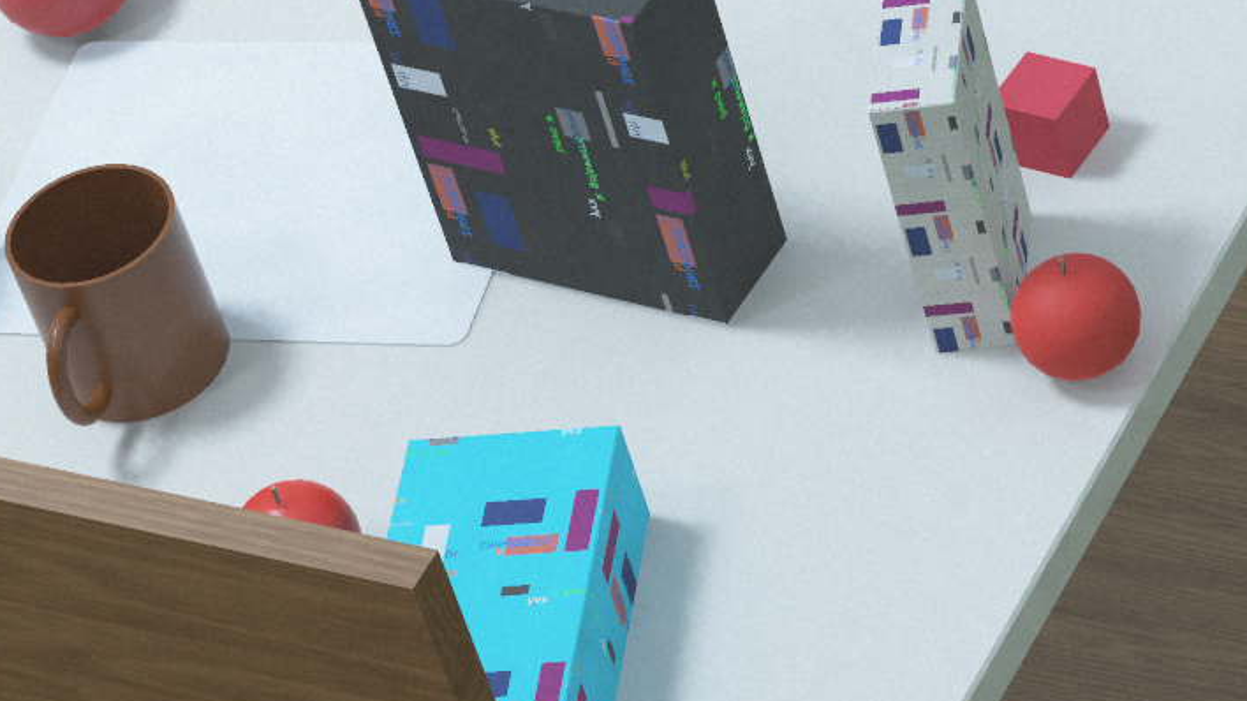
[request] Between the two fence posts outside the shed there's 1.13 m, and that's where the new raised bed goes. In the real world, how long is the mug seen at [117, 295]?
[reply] The overall length of the mug seen at [117, 295] works out to 0.13 m.
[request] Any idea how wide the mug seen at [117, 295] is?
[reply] For the mug seen at [117, 295], the width is 0.09 m.
